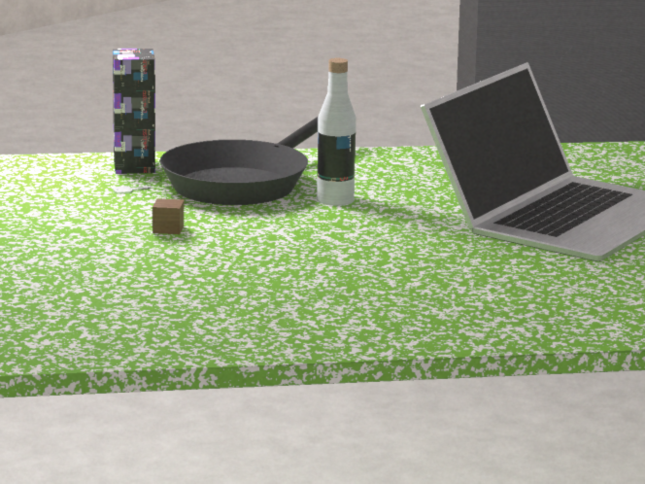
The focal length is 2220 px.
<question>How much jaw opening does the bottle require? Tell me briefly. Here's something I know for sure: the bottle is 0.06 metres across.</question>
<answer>0.06 metres wide.</answer>
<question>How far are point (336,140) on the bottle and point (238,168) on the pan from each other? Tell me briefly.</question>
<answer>It comes to 0.27 metres.</answer>
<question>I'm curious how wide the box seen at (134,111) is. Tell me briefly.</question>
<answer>0.07 metres</answer>
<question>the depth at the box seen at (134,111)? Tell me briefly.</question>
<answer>That's 3.73 metres.</answer>
